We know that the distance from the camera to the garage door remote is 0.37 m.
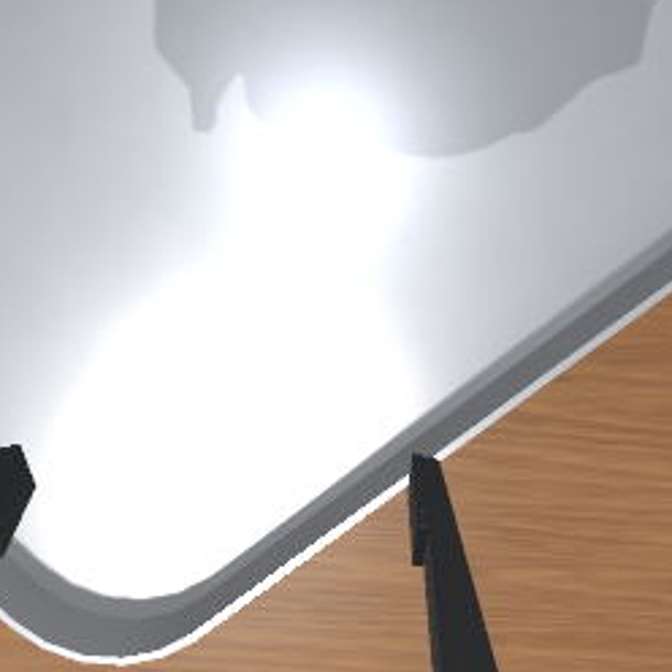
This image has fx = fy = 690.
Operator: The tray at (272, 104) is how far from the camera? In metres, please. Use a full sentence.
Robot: The distance between the lens and the tray at (272, 104) is 0.19 m.
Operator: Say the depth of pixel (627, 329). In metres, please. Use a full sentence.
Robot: Pixel (627, 329) sits 0.21 m from the camera.
